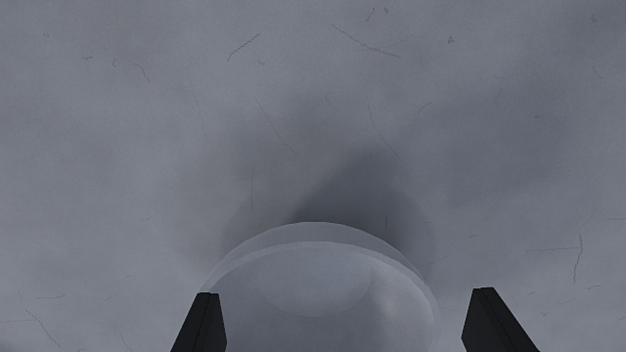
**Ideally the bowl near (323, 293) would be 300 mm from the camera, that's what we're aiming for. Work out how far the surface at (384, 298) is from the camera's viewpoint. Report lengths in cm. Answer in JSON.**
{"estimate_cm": 18.9}

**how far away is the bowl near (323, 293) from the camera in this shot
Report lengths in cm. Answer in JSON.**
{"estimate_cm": 19.5}

